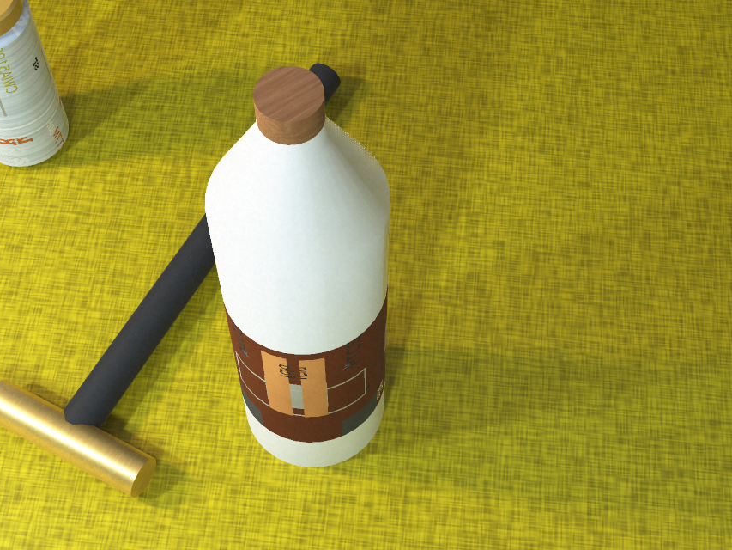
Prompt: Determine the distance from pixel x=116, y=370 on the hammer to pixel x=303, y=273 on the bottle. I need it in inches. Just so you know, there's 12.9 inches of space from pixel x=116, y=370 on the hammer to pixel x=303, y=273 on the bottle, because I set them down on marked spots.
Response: 12.9 inches.

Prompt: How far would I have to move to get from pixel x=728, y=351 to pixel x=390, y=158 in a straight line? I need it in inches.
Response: 13.8 inches.

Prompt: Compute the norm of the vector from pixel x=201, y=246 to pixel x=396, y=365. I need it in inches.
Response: 7.7 inches.

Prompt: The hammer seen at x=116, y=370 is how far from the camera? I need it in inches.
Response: 39.7 inches.

